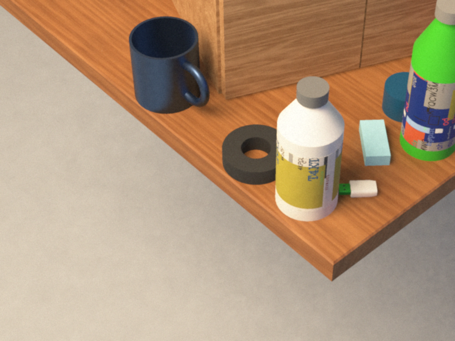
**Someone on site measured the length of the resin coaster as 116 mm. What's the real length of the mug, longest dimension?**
109 mm

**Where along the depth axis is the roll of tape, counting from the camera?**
1032 mm

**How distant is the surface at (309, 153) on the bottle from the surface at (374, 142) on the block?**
150 mm

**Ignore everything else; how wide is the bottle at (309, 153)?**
62 mm

